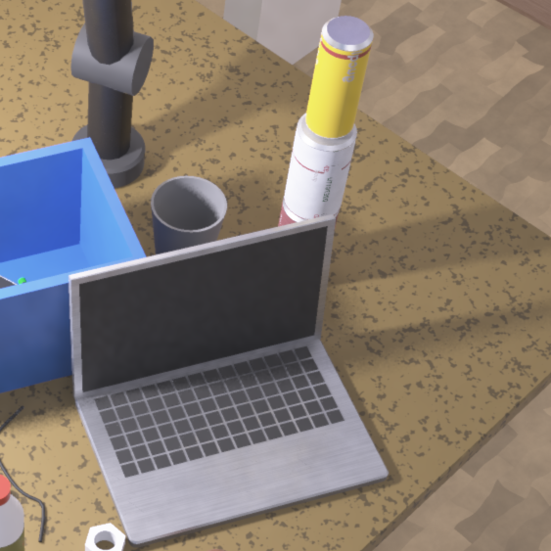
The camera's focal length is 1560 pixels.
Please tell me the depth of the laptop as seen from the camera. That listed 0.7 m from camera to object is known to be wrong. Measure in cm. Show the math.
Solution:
True span ≈ 30.4 cm
Edge pixels: (80, 416), (330, 358)
Span in pixels = sqrt((330 - 80)^2 + (416 - 358)^2) = 257 px
Distance from the camera = focal length * true span / span in pixels = 1560 * 30.4 / 257 = 184.5 cm
